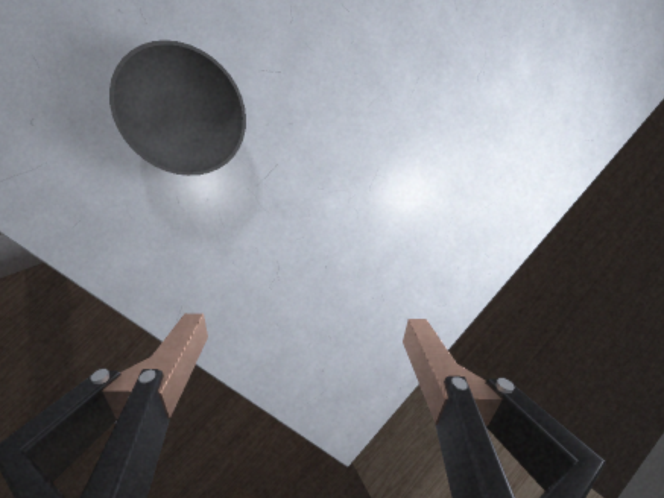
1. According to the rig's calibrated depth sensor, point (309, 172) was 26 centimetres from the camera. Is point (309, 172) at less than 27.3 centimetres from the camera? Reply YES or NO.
YES
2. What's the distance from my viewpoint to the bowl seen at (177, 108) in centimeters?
20.5 centimetres
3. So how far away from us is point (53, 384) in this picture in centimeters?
65.5 centimetres
